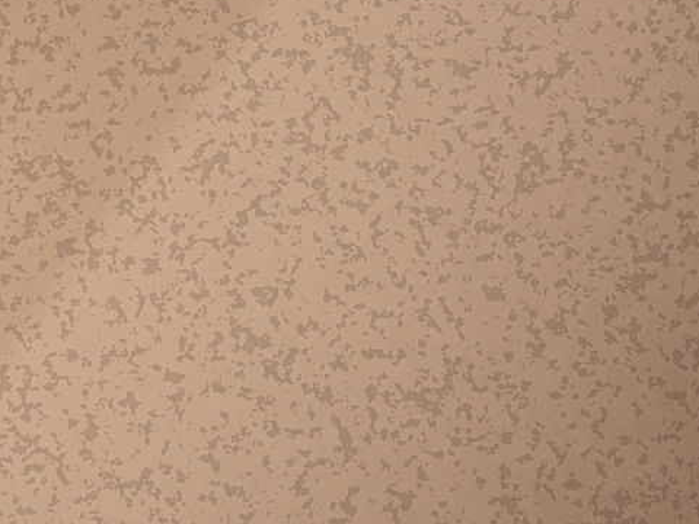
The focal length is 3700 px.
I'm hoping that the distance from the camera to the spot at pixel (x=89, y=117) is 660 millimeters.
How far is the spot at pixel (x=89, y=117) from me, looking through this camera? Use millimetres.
581 millimeters
